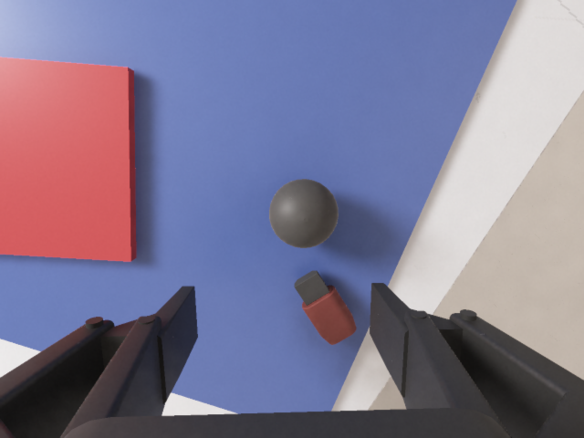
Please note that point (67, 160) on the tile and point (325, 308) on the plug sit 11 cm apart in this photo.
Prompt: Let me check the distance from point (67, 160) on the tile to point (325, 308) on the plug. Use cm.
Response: 11 centimeters.

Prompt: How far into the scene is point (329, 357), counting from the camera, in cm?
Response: 14.4 centimeters.

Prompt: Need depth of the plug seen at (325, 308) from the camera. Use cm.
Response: 13 centimeters.

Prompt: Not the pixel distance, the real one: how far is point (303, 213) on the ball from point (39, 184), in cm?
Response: 9.8 centimeters.

